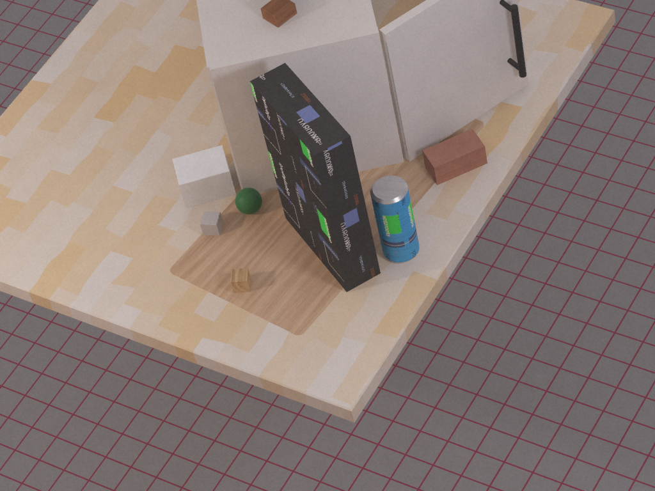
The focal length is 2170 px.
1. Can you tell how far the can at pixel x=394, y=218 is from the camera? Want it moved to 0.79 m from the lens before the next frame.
3.01 m.
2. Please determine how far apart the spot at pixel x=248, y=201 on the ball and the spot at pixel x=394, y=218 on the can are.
0.26 m.
